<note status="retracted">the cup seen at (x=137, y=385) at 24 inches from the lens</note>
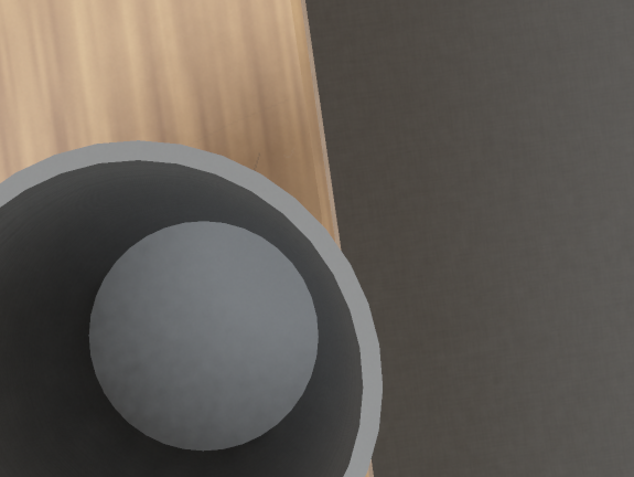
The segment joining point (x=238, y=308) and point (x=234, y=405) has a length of 0.8 inches.
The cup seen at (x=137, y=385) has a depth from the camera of 17 inches.
